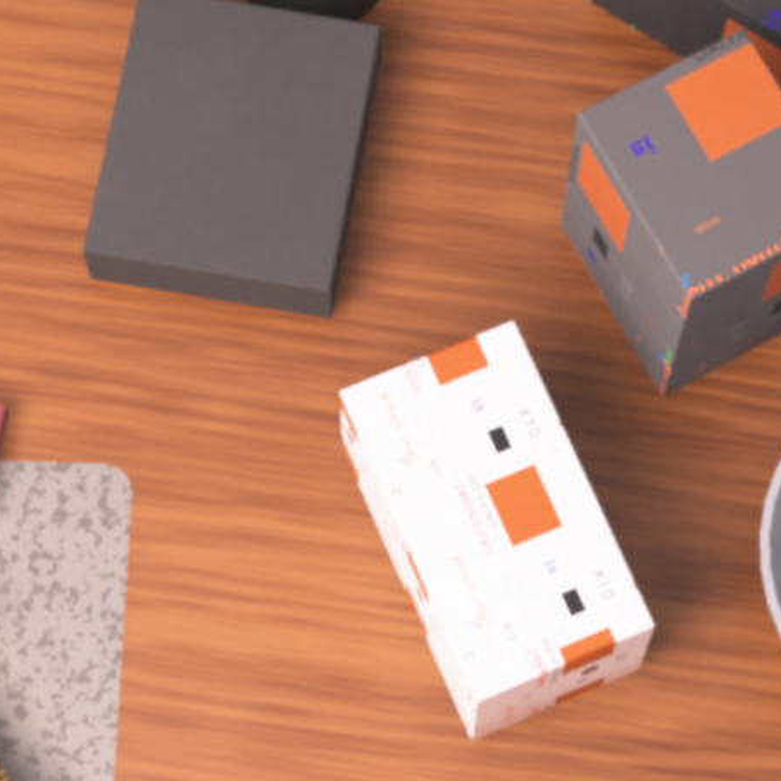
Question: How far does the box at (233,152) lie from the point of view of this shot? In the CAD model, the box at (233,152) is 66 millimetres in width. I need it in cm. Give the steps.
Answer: True size = 6.6 cm (given)
Edge pixels: (109, 128), (357, 175)
Size in the image = sqrt((357 - 109)**2 + (175 - 128)**2) = 252 px
Focal length ~ 3060 px
Depth = focal length * true size / size in the image = 3060 * 6.6 / 252 = 80.1 cm
